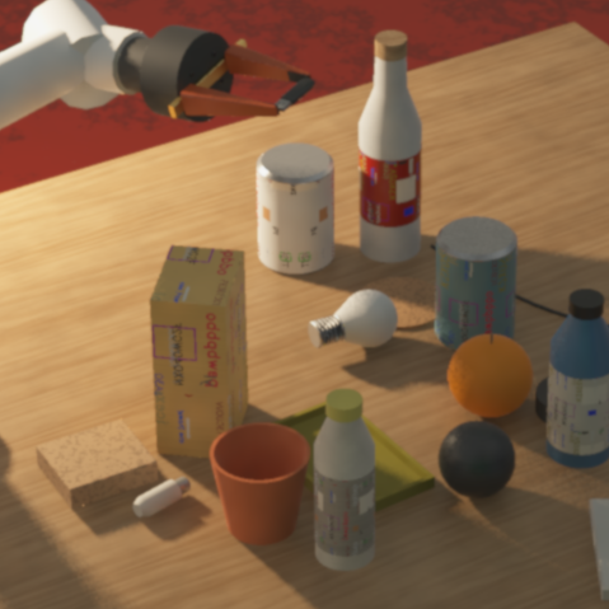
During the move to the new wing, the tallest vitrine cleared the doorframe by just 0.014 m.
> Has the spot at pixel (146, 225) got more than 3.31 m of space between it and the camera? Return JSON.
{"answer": false}
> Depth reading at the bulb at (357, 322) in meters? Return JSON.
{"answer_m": 2.57}
